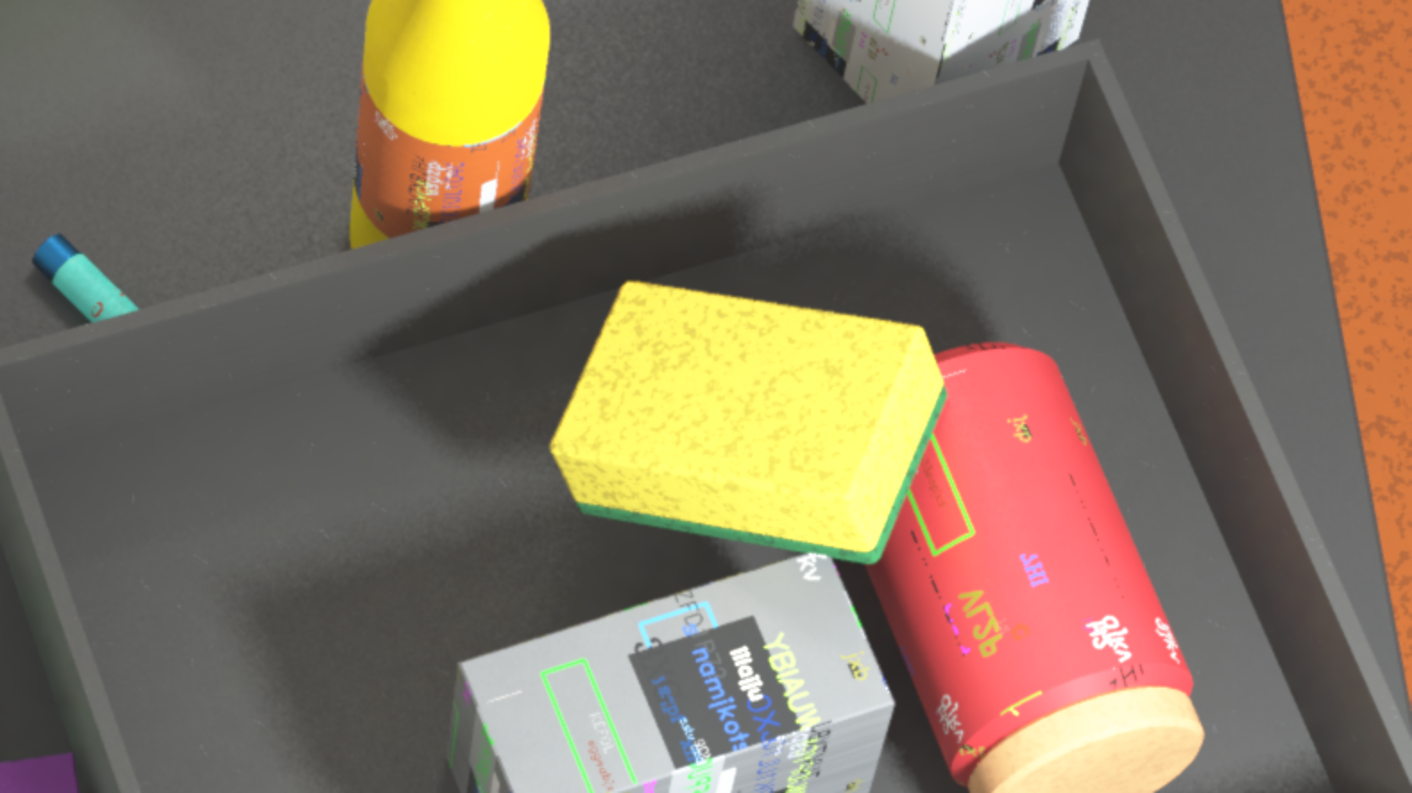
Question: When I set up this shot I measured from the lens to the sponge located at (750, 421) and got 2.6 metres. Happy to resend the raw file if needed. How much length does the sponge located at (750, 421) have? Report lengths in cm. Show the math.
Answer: Distance ≈ 260.0 cm, as given
Endpoints: (575, 388), (923, 450)
Span in the image = √((923 - 575)² + (450 - 388)²) = 353 px
Focal length ≈ 6250 px
Physical span = distance · span in the image / focal length = 260.0 · 353 / 6250 = 14.7 cm
